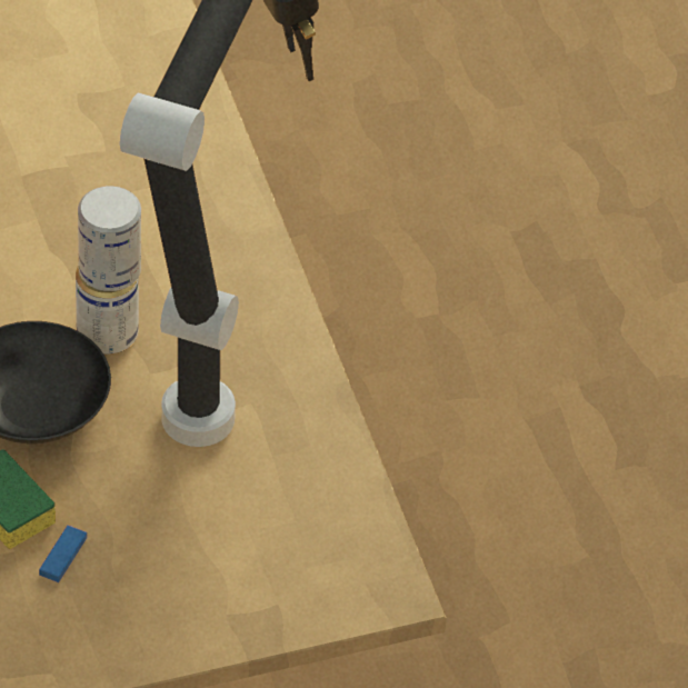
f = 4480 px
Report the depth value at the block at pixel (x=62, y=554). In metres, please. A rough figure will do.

Roughly 5.1 m.

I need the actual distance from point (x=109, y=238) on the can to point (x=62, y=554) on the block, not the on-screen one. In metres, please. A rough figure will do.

Roughly 0.4 m.

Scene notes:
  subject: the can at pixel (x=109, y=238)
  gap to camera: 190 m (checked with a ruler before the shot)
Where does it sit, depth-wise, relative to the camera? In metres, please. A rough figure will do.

About 5.2 m, going by the photo. Is 190 m a typo?

